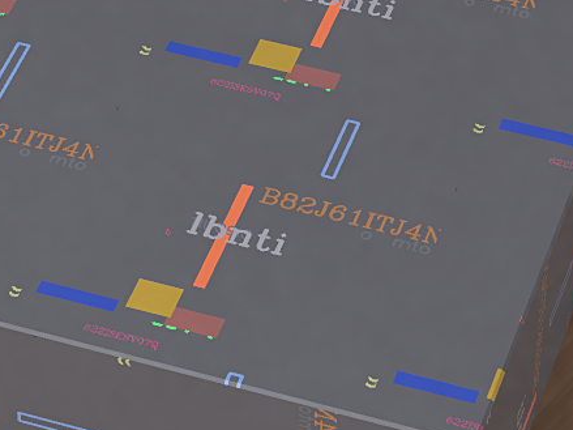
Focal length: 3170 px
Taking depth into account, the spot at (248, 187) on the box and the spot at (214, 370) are 6 centimeters apart.
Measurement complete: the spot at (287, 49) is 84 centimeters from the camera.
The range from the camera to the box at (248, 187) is 80.4 centimeters.
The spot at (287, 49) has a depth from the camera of 84 centimeters.
